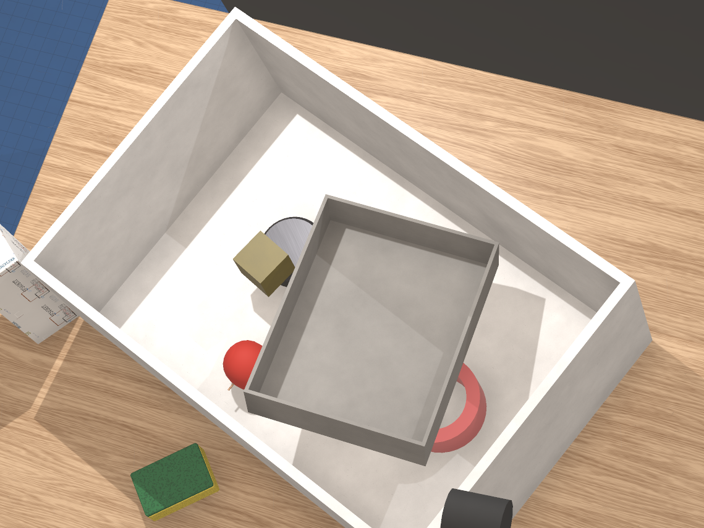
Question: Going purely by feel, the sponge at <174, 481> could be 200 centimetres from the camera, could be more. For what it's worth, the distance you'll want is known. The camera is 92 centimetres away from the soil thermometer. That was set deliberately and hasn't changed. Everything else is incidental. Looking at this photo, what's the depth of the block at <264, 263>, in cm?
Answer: 249 centimetres.

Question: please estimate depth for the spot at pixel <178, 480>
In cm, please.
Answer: 248 centimetres.

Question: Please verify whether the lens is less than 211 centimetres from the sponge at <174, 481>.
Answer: No.

